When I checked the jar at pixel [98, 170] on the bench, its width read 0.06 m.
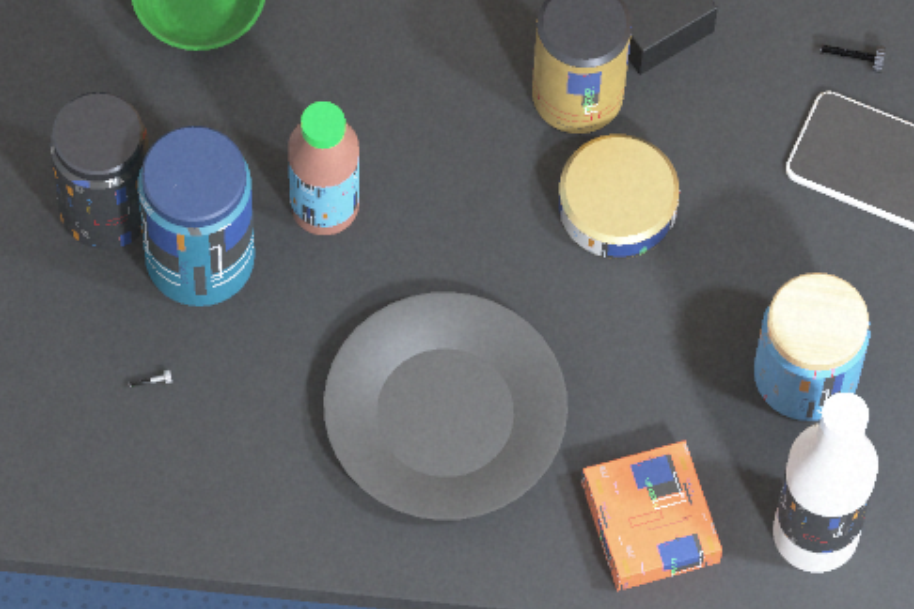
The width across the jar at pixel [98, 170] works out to 0.06 m.
